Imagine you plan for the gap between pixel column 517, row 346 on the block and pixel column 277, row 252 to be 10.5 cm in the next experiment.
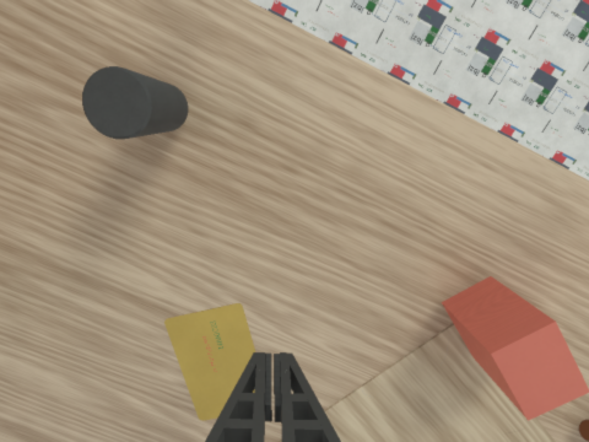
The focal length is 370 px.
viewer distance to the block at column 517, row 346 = 19.8 cm
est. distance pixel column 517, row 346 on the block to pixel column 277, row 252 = 13.5 cm
